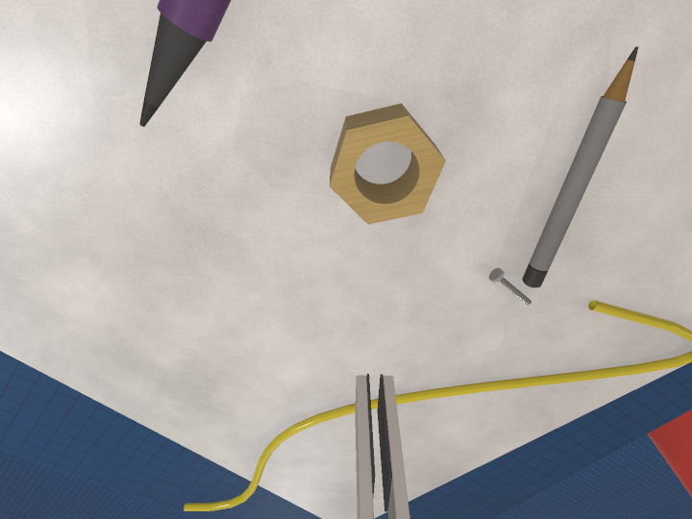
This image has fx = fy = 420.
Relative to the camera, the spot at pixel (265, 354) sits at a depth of 23.5 cm.
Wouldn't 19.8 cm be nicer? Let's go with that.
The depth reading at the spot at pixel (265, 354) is 23.5 cm.
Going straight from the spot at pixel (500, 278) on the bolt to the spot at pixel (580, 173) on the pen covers 5.7 cm.
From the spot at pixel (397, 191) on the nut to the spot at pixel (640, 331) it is 16.5 cm.
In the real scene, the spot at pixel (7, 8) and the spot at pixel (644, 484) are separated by 200 cm, point to point.
